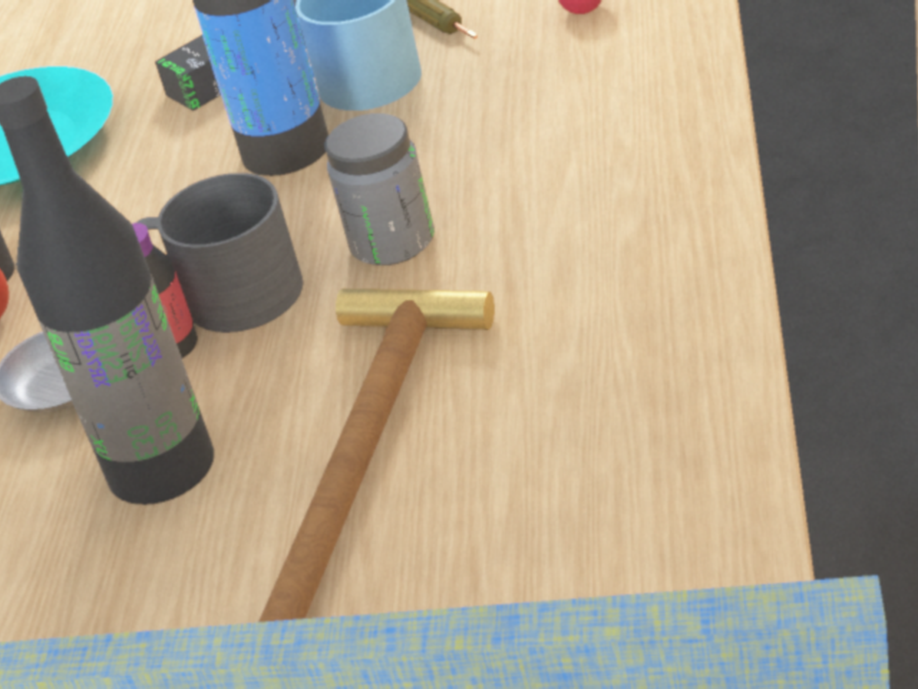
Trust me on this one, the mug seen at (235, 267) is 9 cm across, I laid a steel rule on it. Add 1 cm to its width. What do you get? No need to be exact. 10 cm
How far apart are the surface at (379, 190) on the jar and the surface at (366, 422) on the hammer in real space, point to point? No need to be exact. 20 cm
